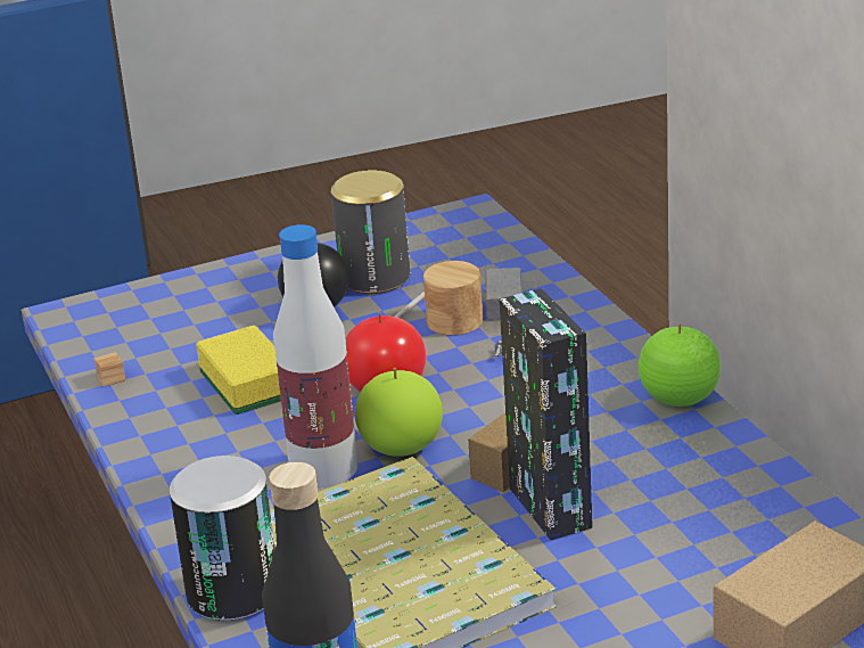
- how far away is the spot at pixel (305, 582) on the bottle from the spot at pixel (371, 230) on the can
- 0.7m
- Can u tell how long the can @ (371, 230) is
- 0.13m
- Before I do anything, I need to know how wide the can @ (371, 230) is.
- 0.07m
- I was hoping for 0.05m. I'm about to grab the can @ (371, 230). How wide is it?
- 0.07m
